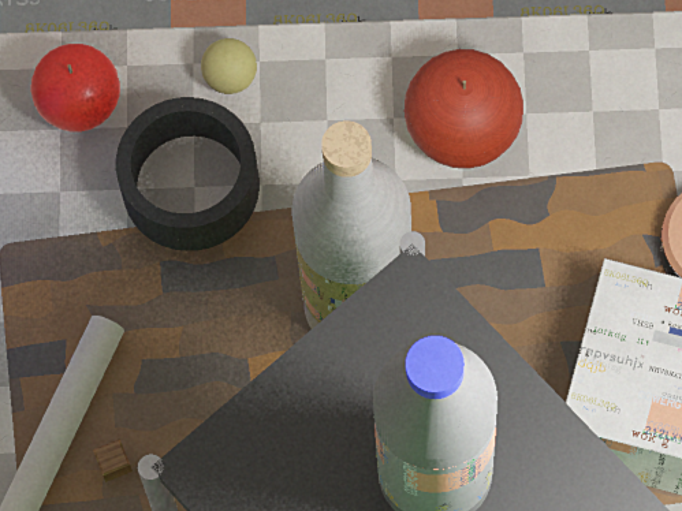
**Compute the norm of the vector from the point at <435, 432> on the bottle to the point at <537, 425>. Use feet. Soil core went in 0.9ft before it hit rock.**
0.6ft

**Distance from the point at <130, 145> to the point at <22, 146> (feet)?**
0.3ft

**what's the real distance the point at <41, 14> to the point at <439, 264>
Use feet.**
3.5ft

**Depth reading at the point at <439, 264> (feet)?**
6.9ft

